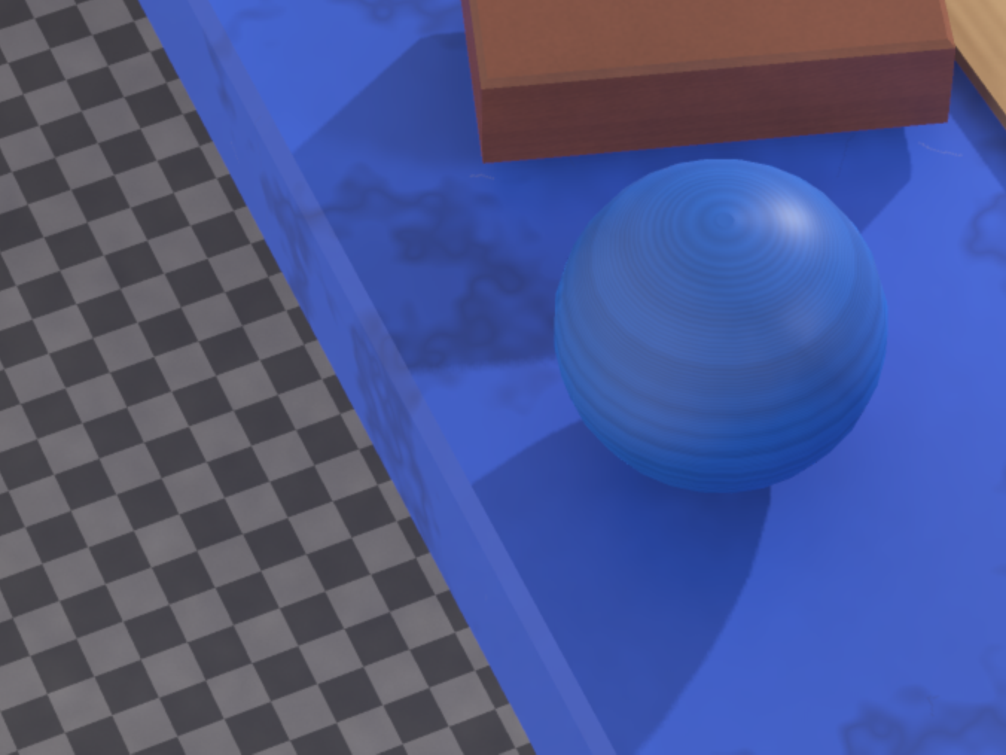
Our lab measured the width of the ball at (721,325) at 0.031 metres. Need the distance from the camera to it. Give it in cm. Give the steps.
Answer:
Actual size = 3.1 cm (given)
Edge pixels: (555, 326), (886, 326)
Apparent size = 886 − 555 = 331 px
Focal length ≈ 4580 px
Depth = focal length × actual size / apparent size = 4580 × 3.1 / 331 = 42.9 cm
